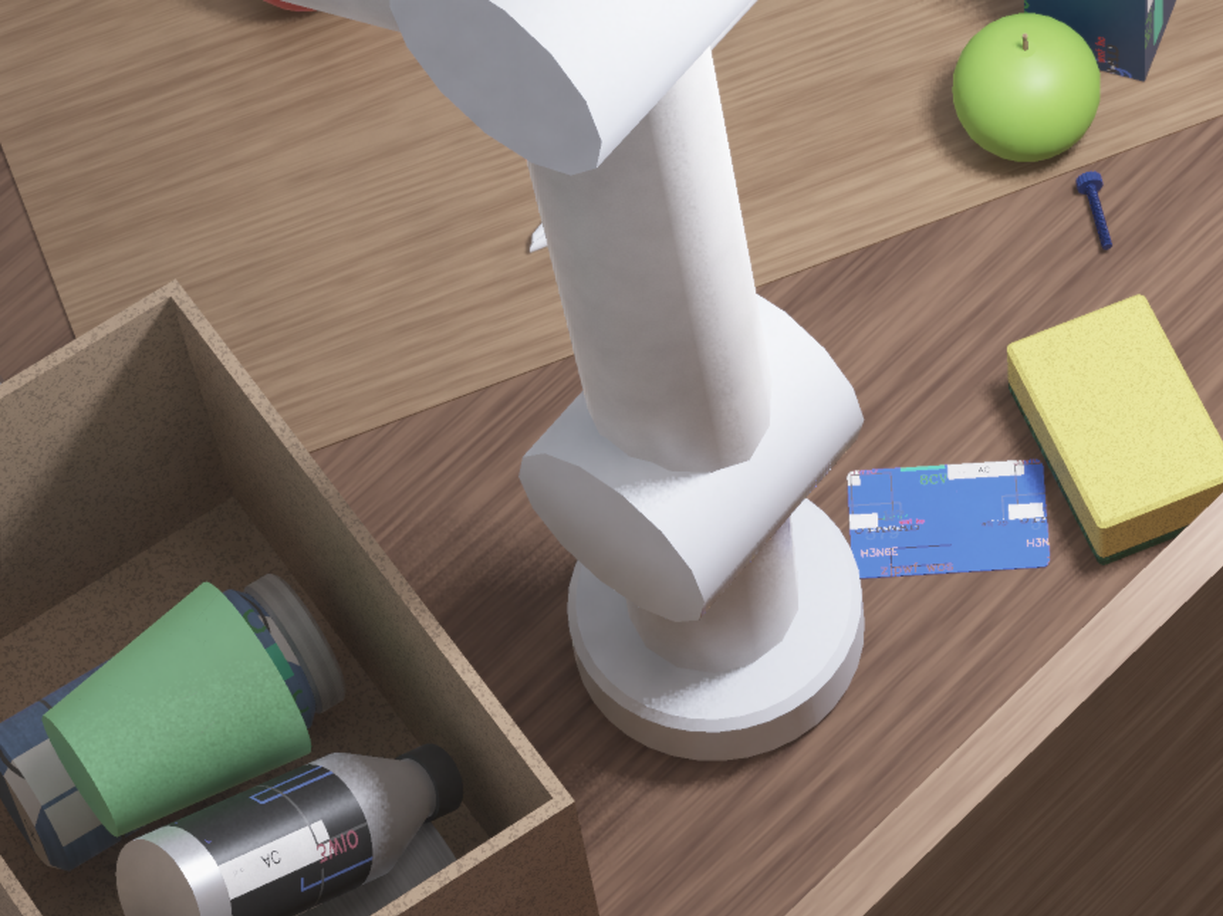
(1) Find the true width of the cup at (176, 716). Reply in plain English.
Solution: I'd estimate 0.1 m.
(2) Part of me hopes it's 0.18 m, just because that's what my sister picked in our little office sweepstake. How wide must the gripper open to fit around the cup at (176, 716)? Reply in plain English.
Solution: Somewhere near 0.1 m.
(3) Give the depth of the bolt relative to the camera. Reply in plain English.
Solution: The camera is 2.26 m from the bolt.
